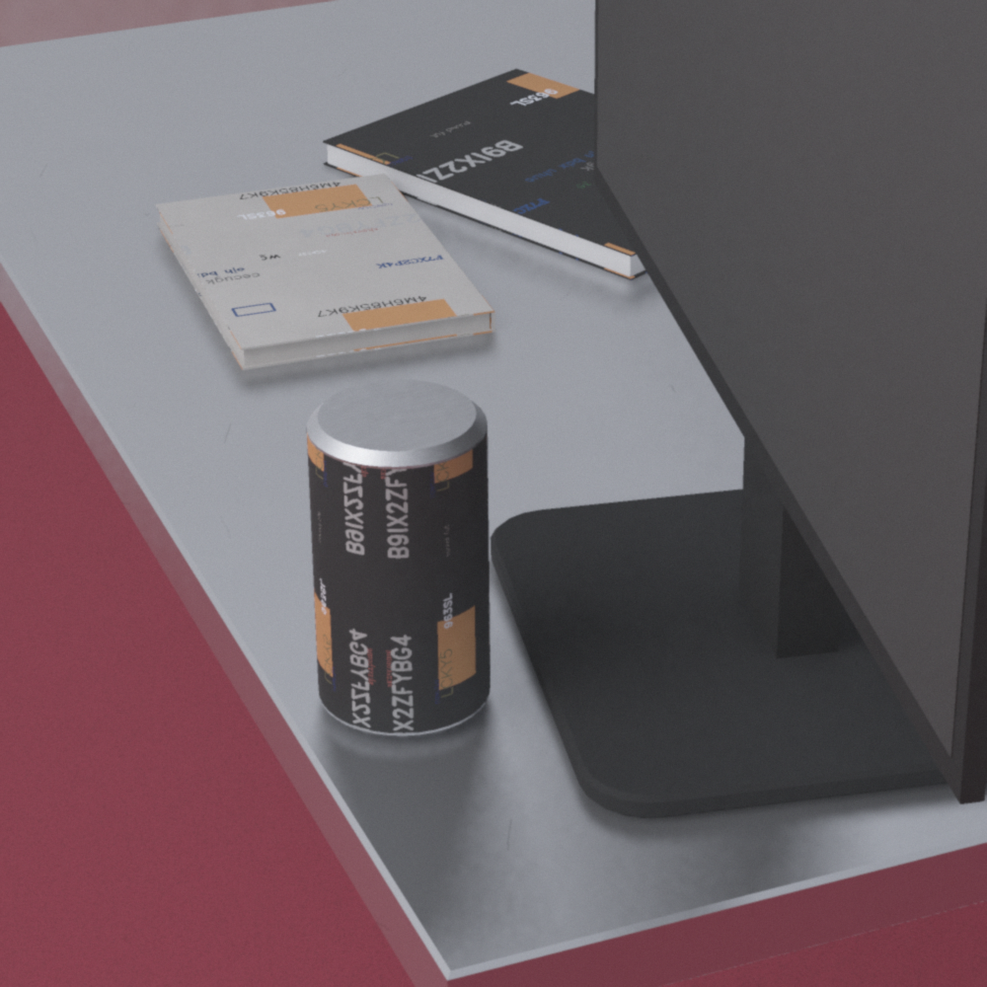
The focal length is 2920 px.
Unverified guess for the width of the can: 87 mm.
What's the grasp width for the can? 65 mm.
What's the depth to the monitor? 974 mm.
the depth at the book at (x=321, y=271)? 1447 mm.
